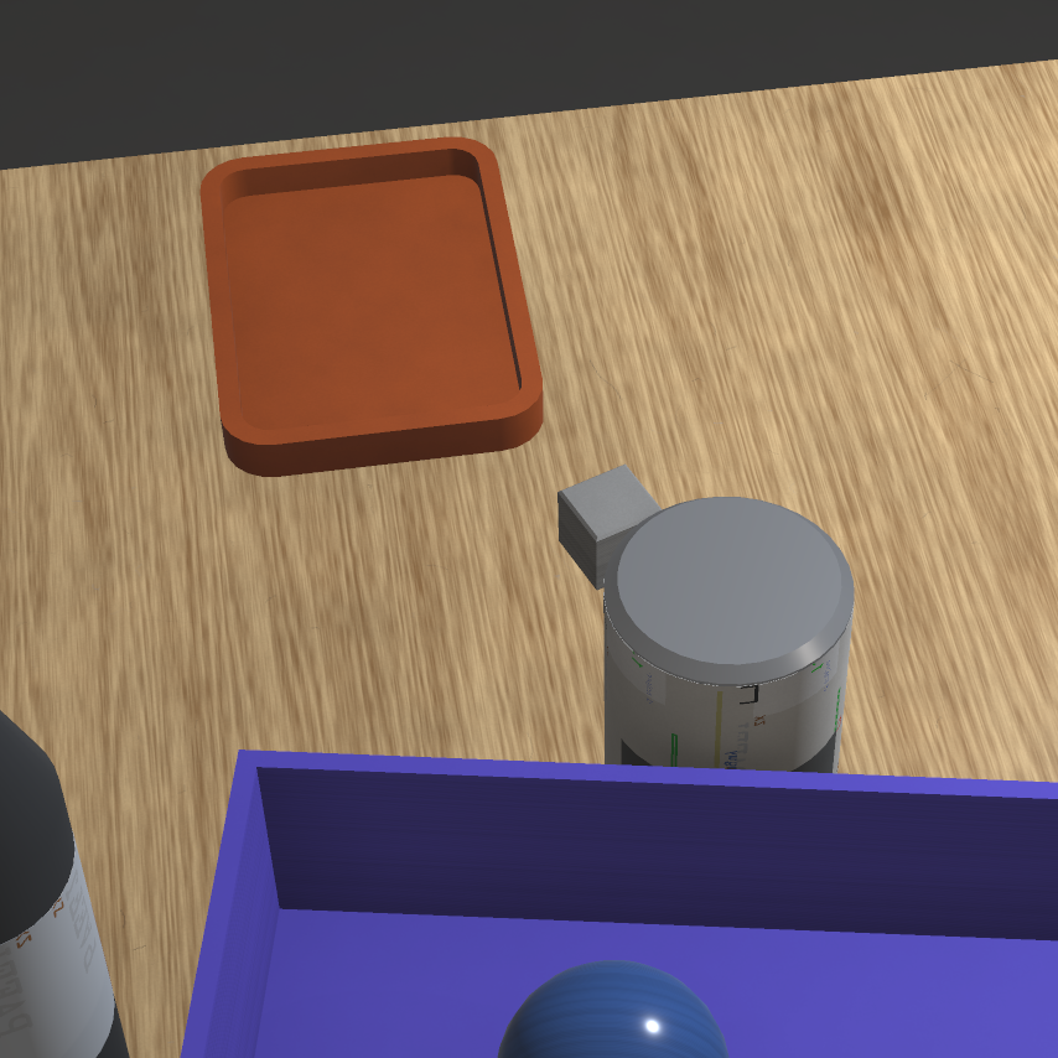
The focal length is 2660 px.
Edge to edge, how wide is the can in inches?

2.8 inches

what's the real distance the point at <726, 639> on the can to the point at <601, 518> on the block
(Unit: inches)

6.1 inches

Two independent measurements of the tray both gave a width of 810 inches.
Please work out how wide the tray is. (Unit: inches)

That 810 inches doesn't fit this picture. I'd estimate 4.6 inches.

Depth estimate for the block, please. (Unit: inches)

35.9 inches

